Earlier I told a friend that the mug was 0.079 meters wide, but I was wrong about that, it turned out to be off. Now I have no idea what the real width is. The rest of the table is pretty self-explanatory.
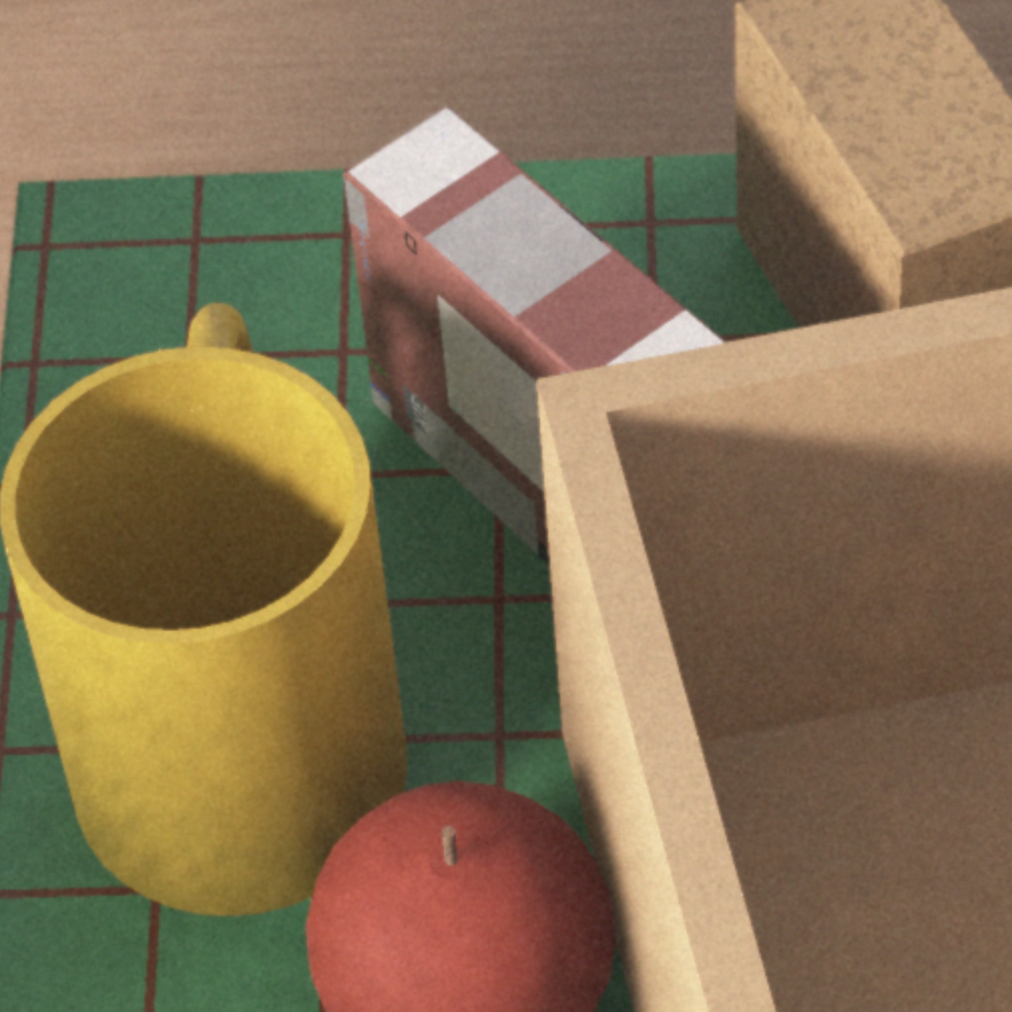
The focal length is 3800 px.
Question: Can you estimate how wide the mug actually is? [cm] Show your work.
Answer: Depth ≈ 73.5 cm
Endpoints: (37, 661), (383, 570)
Apparent size = √((383 − 37)² + (661 − 570)²) = 358 px
Actual size = depth × apparent size / focal length = 73.5 × 358 / 3800 = 6.9 cm
